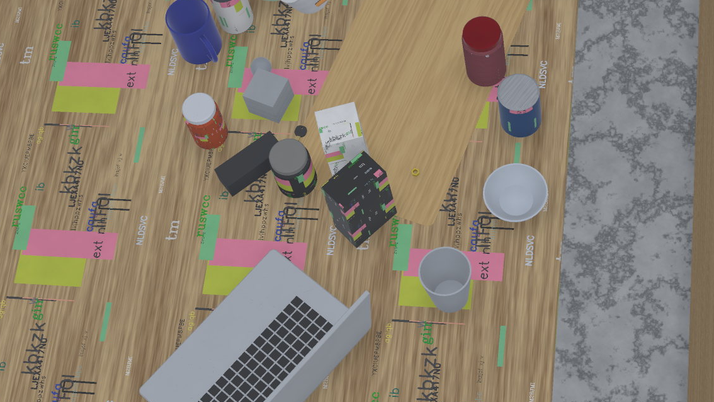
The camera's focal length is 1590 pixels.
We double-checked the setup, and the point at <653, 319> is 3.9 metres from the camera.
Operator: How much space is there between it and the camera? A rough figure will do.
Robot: 3.9 metres
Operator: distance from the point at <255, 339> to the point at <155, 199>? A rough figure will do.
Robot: around 0.4 metres
